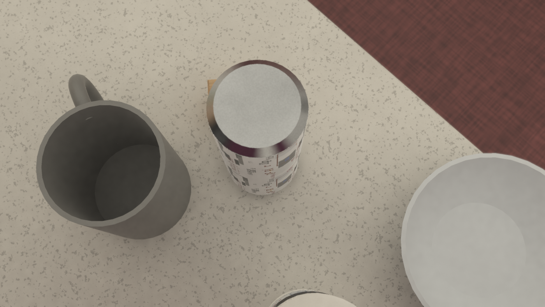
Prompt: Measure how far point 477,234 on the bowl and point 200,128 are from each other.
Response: Approximately 21.7 cm.

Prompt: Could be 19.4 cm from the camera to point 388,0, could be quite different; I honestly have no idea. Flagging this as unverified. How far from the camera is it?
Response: Approximately 118.3 cm.

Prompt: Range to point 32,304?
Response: Approximately 38.7 cm.

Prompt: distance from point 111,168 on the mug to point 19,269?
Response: Approximately 9.6 cm.

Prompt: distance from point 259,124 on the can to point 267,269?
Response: Approximately 15.1 cm.

